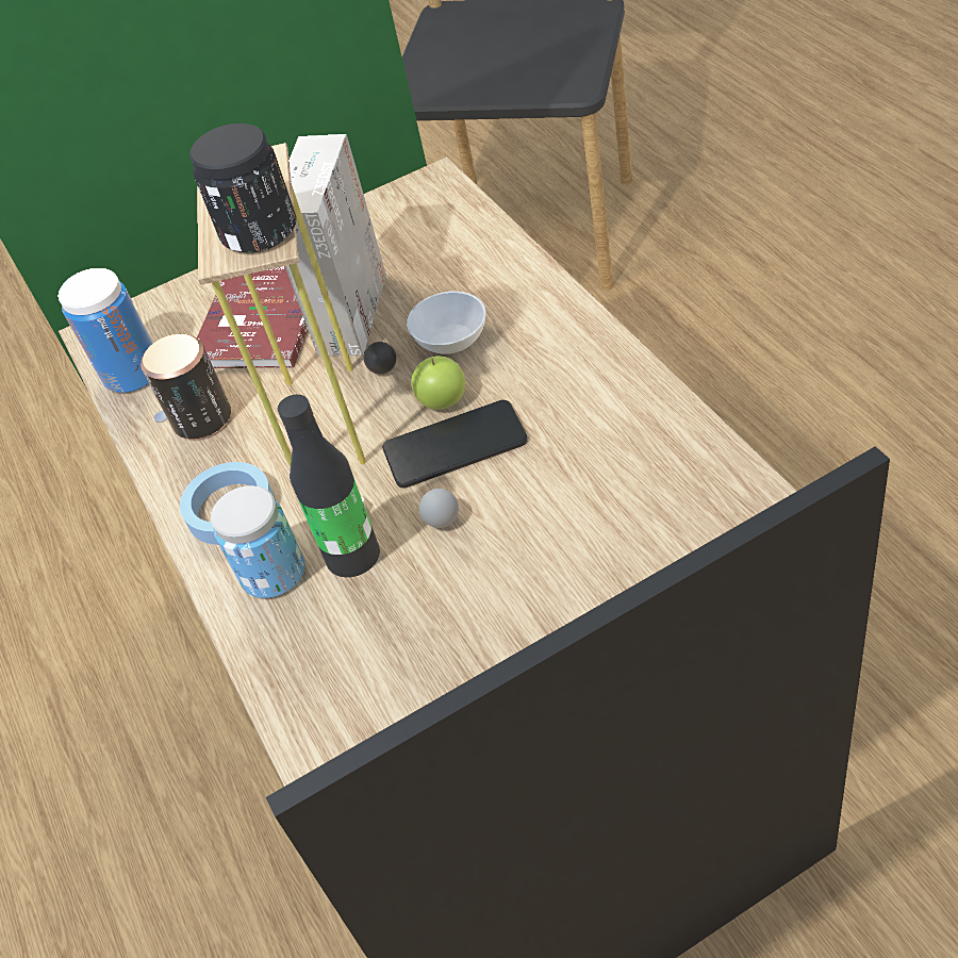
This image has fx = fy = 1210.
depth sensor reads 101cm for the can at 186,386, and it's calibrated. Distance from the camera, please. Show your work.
Distance from the camera ≈ 101.0 cm (from the question)
Answer: 101.0 cm
